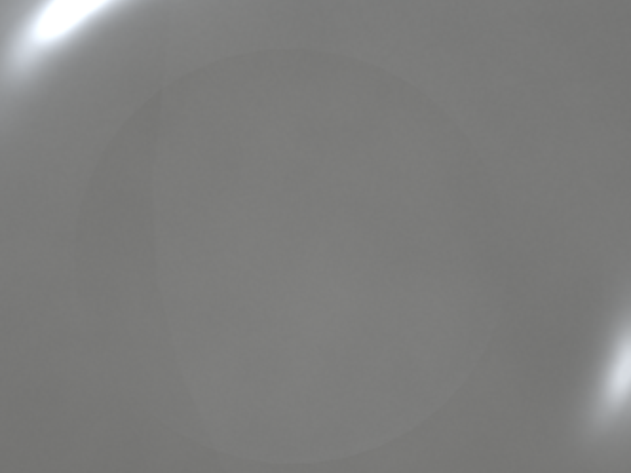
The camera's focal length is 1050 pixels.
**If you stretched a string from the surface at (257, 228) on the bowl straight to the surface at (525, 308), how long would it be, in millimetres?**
About 50 mm, straight-line.

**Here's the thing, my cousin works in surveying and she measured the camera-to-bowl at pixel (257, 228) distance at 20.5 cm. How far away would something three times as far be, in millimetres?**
That would be 615 mm.

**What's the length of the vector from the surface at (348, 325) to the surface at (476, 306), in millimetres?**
I get 25 mm.

